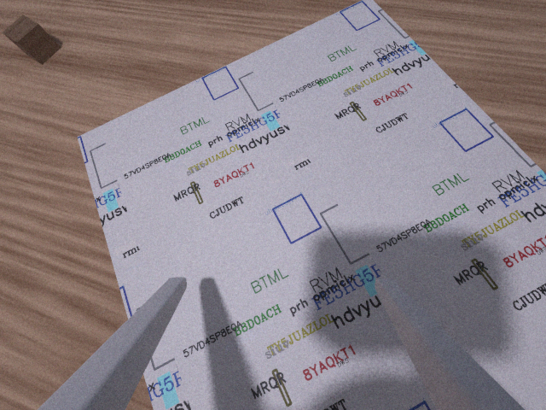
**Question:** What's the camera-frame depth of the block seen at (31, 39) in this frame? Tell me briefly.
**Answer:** The block seen at (31, 39) sits about 18.8 centimetres away.

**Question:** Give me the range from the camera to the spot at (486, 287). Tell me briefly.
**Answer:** Close to 12.1 centimetres.

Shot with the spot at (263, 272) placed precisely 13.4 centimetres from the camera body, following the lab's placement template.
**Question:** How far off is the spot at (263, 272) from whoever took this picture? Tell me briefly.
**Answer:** It's 13.4 centimetres.

